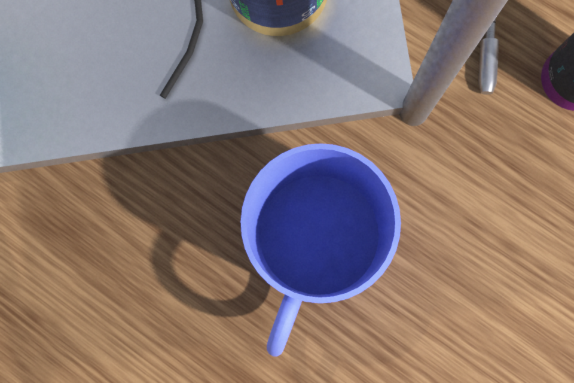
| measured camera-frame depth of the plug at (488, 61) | 45 centimetres |
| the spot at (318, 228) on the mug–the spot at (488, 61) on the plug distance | 16.1 centimetres |
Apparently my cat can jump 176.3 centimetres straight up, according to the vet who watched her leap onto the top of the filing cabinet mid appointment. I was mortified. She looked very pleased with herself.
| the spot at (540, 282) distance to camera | 44.1 centimetres |
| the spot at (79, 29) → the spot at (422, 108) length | 24 centimetres |
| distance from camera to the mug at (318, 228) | 44.7 centimetres |
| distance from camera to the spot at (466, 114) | 45.8 centimetres |
